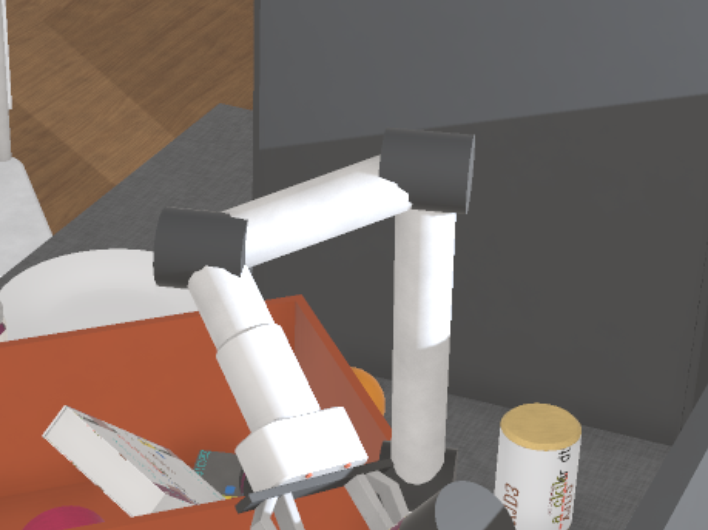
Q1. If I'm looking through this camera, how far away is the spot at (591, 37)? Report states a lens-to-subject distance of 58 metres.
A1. I think there's been a mix-up: it looks like 1.78 metres, not 58 metres.

